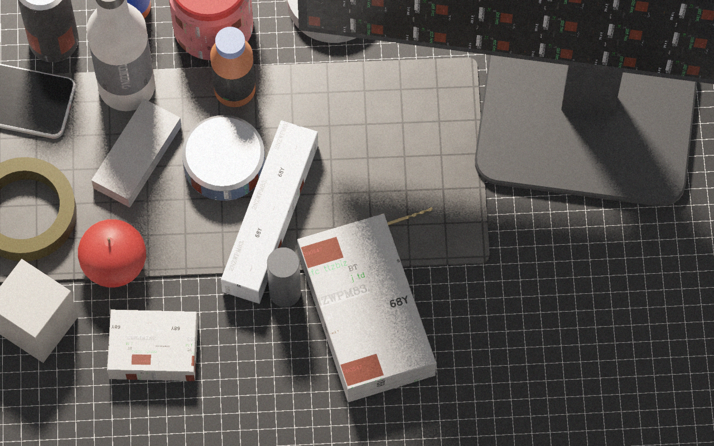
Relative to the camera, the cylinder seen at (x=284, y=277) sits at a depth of 2.8 m.
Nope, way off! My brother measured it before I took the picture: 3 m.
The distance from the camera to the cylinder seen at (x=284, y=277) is 3 m.
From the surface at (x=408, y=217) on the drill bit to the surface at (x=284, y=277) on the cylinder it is 0.2 m.
